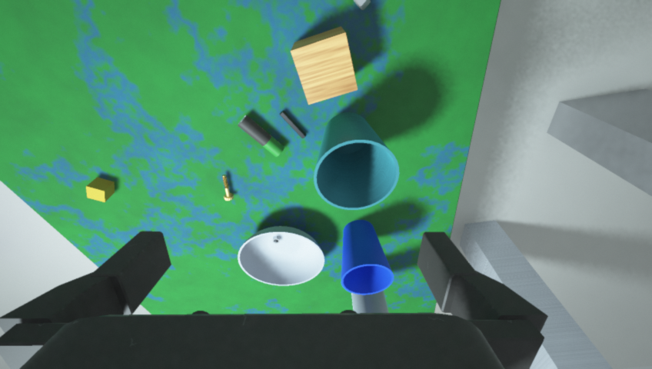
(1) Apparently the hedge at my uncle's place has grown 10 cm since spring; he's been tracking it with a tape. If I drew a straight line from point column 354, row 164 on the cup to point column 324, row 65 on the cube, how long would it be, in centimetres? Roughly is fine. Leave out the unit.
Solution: 14
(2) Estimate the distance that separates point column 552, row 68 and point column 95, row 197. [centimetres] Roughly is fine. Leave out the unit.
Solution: 161
